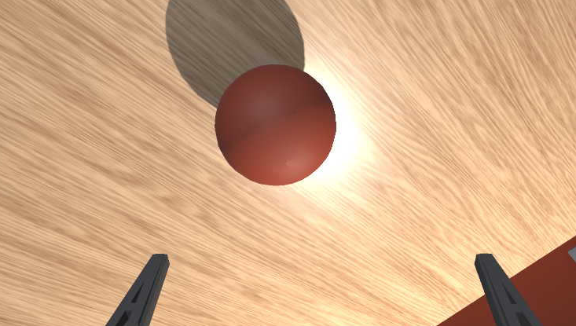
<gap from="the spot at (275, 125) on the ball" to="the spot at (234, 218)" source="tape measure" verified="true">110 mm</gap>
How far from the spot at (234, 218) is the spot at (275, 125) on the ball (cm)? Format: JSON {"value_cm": 11}
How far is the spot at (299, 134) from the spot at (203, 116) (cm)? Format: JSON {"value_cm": 6.4}
